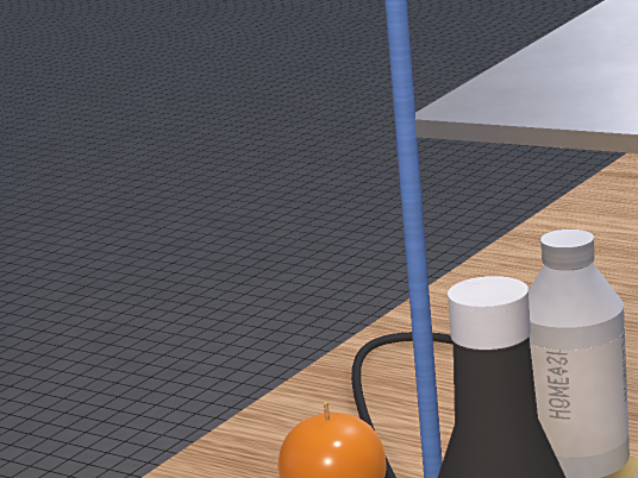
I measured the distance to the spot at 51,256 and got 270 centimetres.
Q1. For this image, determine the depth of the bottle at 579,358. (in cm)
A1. It's 68.9 centimetres away.

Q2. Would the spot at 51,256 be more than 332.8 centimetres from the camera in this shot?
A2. no

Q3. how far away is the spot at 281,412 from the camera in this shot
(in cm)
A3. 80.8 centimetres.

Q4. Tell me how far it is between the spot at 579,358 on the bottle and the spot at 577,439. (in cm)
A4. It comes to 3.7 centimetres.

